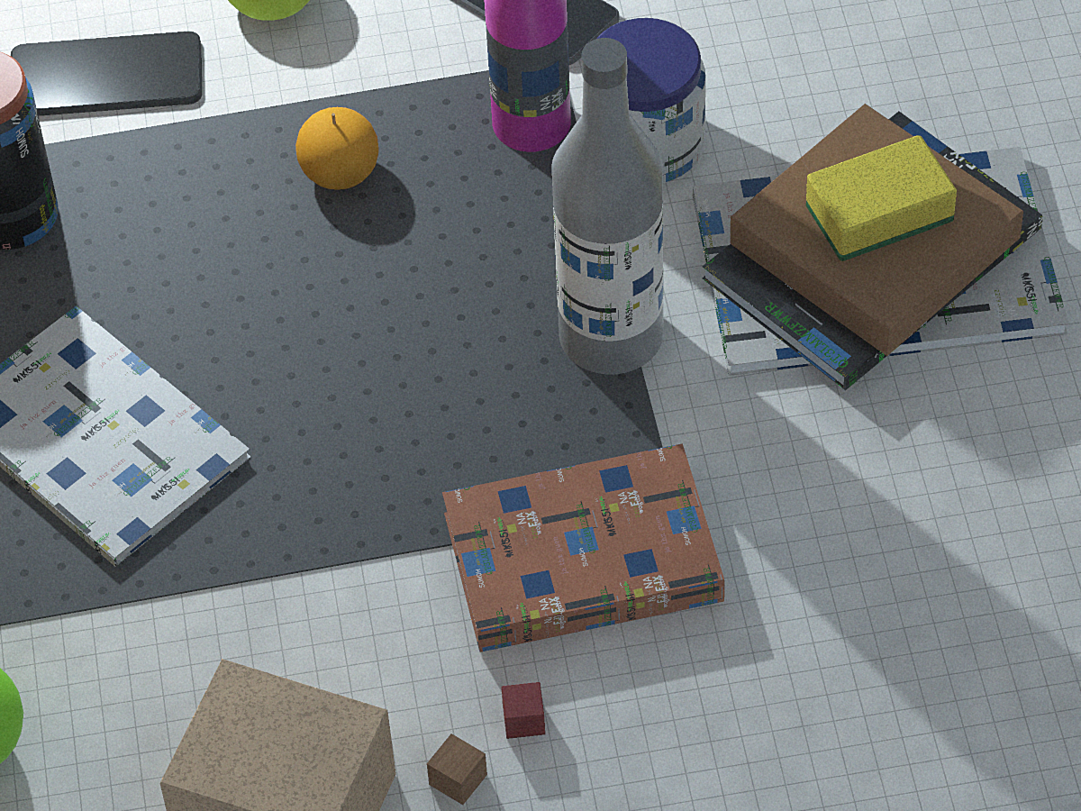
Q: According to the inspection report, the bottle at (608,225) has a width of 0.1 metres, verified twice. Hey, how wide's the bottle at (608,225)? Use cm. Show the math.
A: Physical size ~ 10.0 cm (given)
There's nothing to calculate: the width is 10.0 cm.
